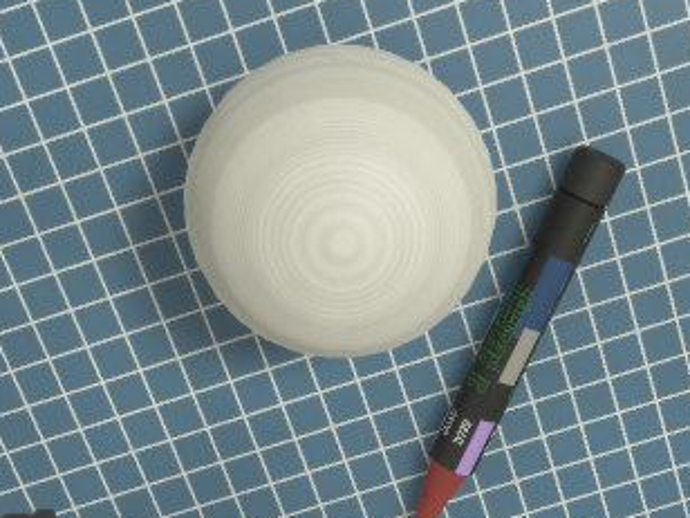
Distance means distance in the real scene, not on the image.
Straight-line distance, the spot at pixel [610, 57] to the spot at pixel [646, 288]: 2.3 inches.
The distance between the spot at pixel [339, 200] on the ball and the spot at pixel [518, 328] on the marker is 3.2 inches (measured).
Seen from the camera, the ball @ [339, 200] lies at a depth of 8.6 inches.
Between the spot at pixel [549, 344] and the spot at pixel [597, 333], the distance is 0.5 inches.
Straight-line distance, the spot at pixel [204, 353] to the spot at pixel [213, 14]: 3.3 inches.
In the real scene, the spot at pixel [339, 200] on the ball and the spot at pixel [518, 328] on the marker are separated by 3.2 inches, point to point.
